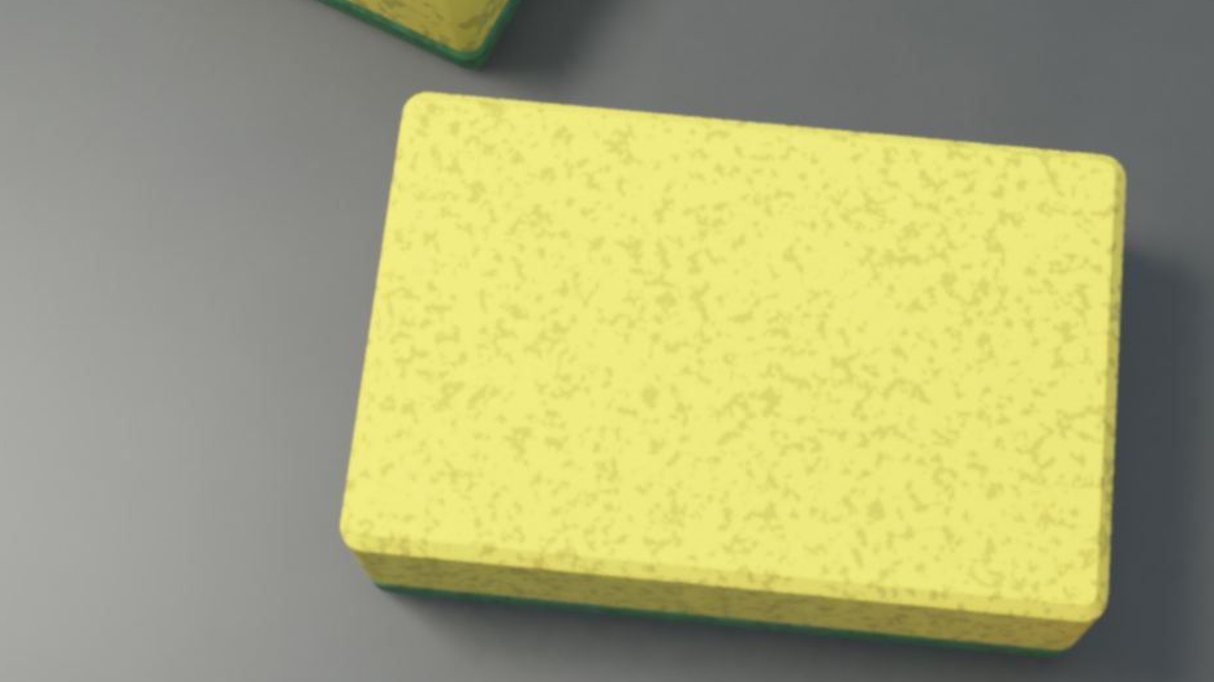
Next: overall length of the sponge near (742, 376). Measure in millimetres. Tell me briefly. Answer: 110 mm.
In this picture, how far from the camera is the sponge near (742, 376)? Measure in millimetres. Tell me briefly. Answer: Its depth is about 335 mm.
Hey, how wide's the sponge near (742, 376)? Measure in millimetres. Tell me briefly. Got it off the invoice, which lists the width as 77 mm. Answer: 77 mm
